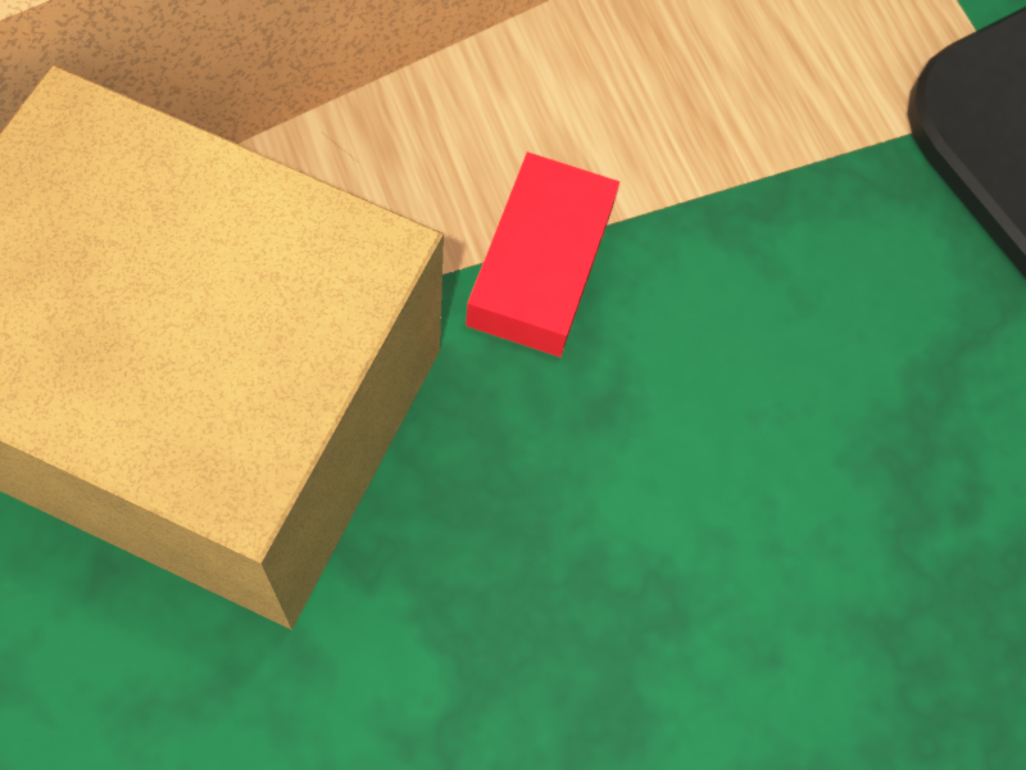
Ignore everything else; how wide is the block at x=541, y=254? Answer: Approx. 2.6 centimetres
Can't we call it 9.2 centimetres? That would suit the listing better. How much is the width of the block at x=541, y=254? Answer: Approx. 2.6 centimetres
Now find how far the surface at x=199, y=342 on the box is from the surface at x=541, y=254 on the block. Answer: Approx. 10 centimetres
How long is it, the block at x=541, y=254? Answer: Approx. 4.9 centimetres
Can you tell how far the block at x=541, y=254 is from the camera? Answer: Approx. 30.9 centimetres
